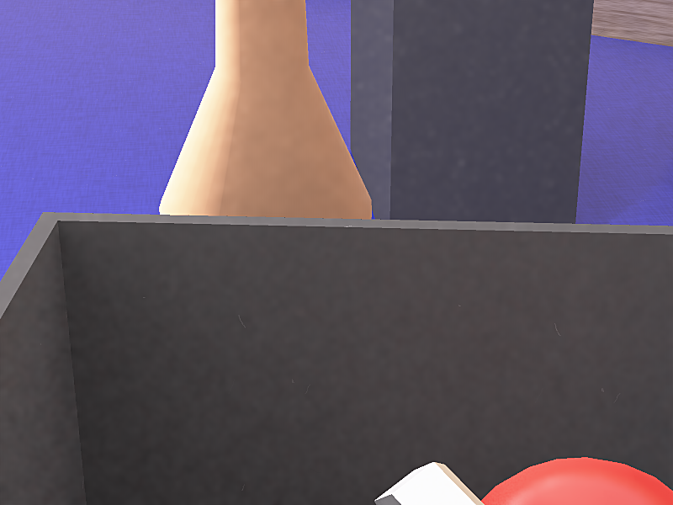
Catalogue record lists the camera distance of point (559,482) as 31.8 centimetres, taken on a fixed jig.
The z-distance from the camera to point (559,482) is 31.8 centimetres.
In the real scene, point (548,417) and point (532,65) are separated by 184.3 centimetres, point to point.
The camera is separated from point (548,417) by 41 centimetres.
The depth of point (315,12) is 371.5 centimetres.
